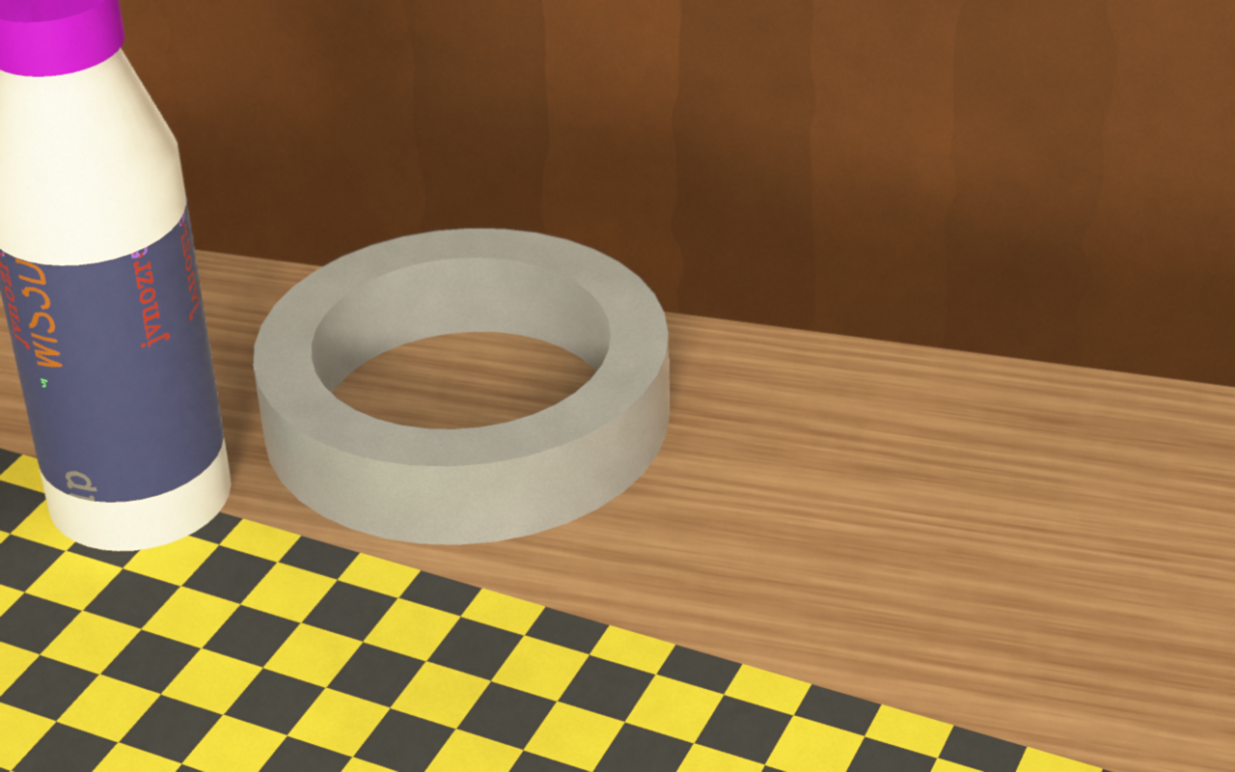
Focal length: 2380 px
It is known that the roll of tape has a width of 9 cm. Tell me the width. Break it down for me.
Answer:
Real size ≈ 9.0 cm, as given
There's nothing to calculate: the width is 9.0 cm.
